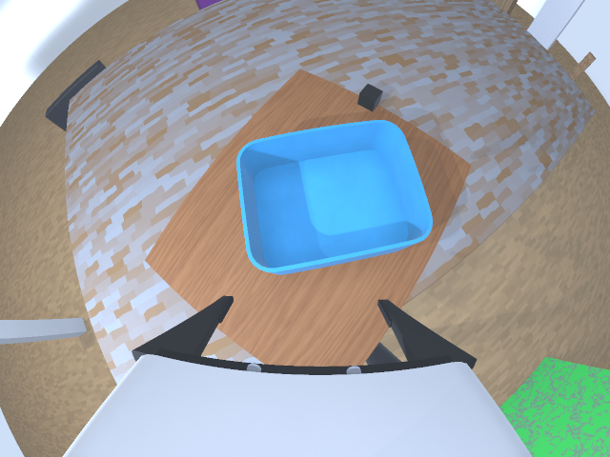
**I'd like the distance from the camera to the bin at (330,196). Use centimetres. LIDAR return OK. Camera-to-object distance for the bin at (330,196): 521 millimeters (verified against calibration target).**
52.1 centimeters.

